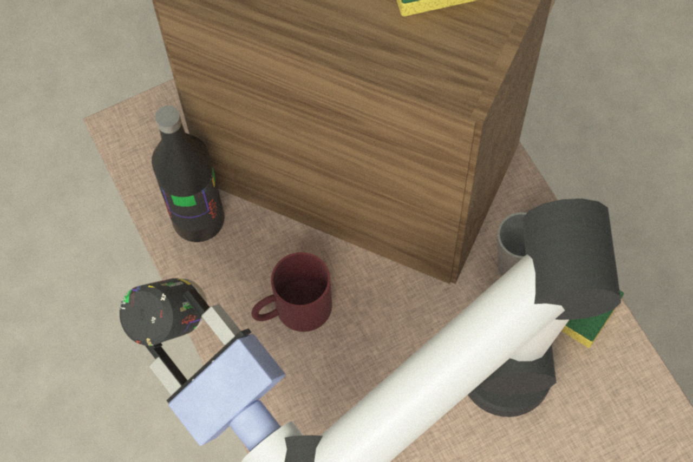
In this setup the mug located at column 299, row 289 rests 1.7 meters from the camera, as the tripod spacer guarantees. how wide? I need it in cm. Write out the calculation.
Depth = 170.0 cm (given)
Endpoints: (271, 284), (331, 299)
Size in pixels = √((331 − 271)² + (299 − 284)²) = 62 px
Focal length ≈ 1250 px
True size = depth × size in pixels / focal length = 170.0 × 62 / 1250 = 8.4 cm
